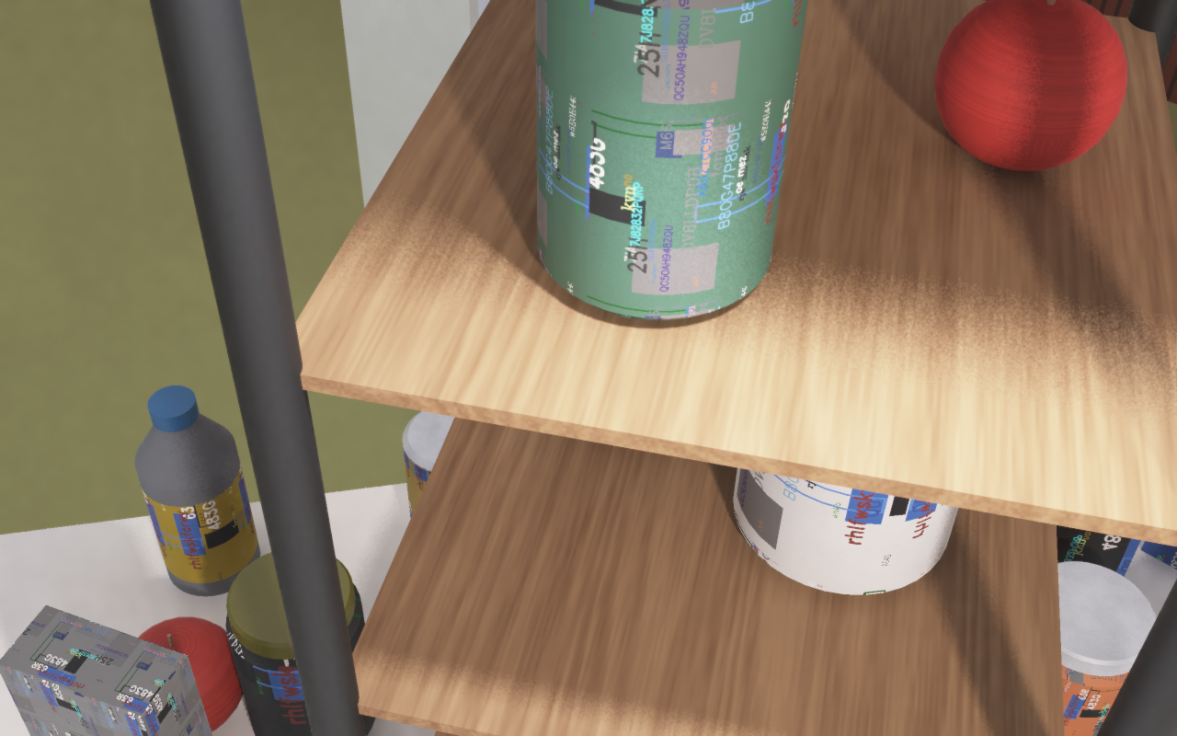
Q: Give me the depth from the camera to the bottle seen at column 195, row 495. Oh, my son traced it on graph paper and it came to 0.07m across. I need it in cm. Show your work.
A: Physical span = 7.0 cm, as given
Opposite edges: (147, 502), (243, 478)
Span in pixels = √((243 − 147)² + (502 − 478)²) = 99 px
Focal length ≈ 1330 px
Depth = focal length × physical span ÷ span in pixels = 1330 × 7.0 ÷ 99 = 94.0 cm
